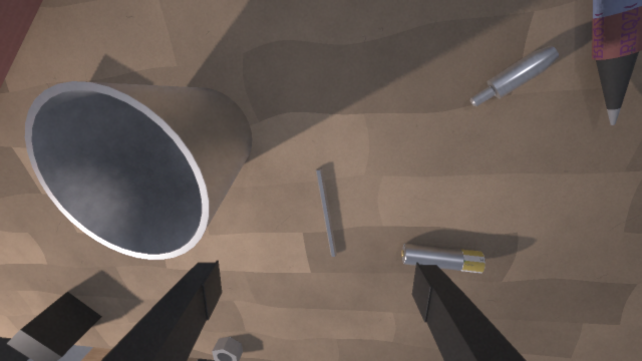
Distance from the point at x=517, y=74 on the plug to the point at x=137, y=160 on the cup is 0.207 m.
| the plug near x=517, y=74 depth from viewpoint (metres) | 0.13 |
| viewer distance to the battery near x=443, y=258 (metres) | 0.18 |
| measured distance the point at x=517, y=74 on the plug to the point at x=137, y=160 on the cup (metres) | 0.207 |
